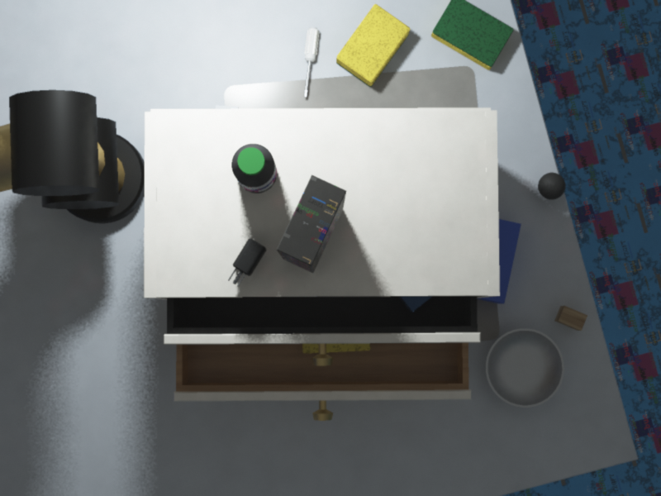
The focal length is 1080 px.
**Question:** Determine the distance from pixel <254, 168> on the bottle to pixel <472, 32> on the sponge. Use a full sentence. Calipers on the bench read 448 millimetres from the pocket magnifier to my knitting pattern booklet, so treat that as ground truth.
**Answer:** A string stretched from pixel <254, 168> on the bottle to pixel <472, 32> on the sponge would measure 525 millimetres.

